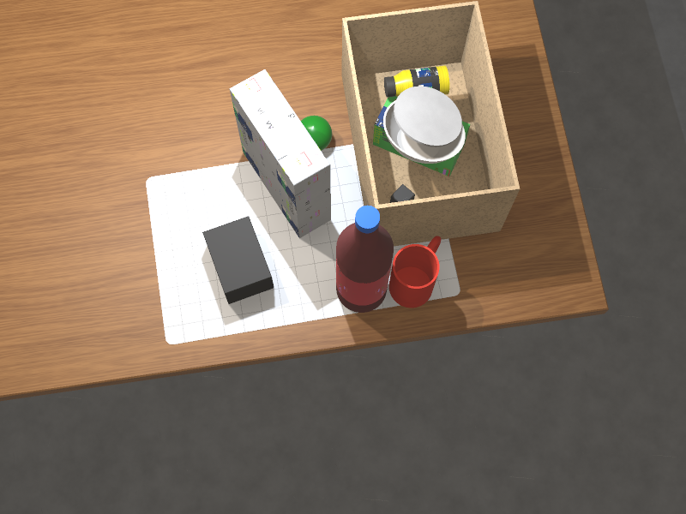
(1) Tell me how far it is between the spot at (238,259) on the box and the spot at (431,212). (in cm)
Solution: Estimated: 29 cm.
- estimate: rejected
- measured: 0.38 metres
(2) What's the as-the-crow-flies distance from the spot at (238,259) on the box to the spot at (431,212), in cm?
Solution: Based on your figure, 38 cm.
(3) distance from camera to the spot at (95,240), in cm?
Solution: Depth: 197 cm.
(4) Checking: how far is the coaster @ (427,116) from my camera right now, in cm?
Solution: It's 189 cm away.
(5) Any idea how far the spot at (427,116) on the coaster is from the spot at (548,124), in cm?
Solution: It comes to 32 cm.
